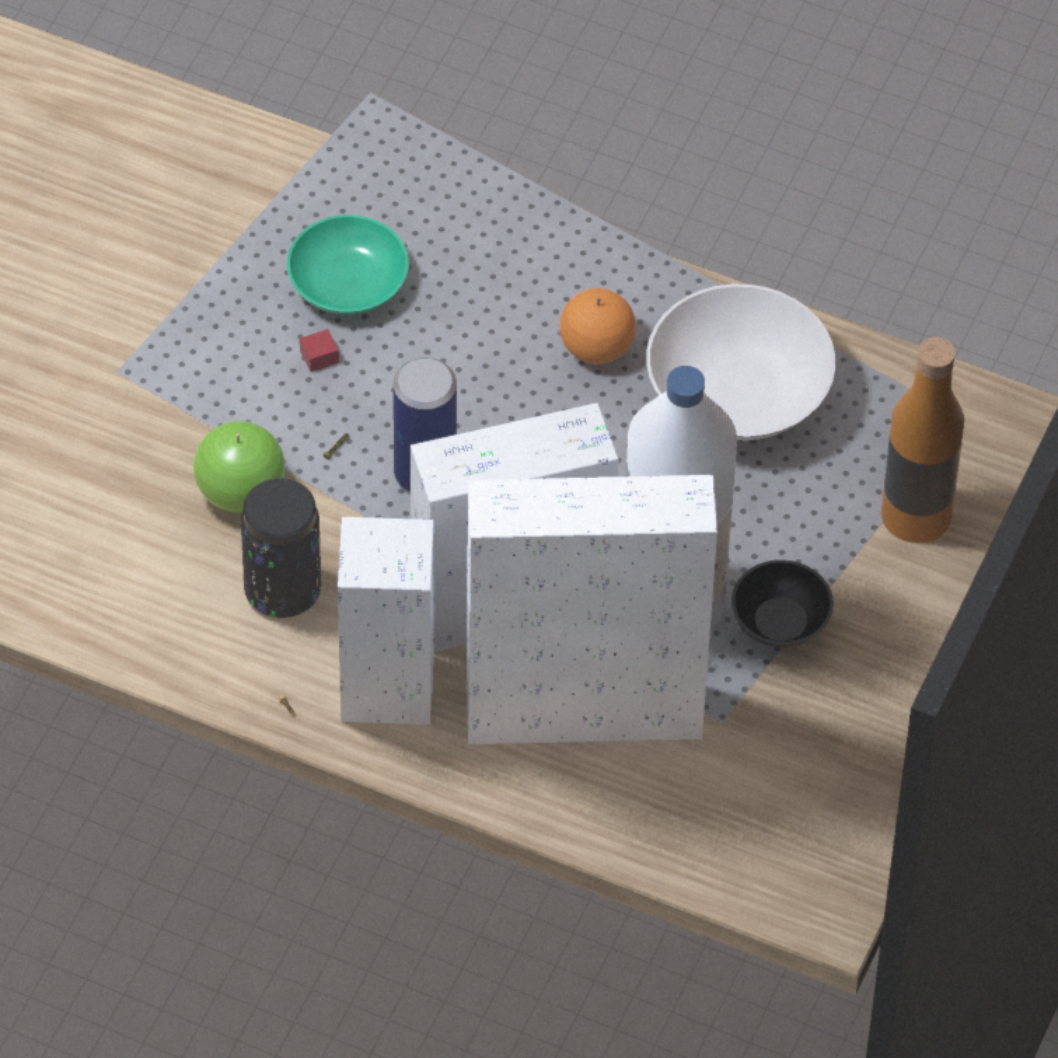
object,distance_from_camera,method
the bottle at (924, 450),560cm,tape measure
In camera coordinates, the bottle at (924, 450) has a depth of 560cm.
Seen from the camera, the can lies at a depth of 564cm.
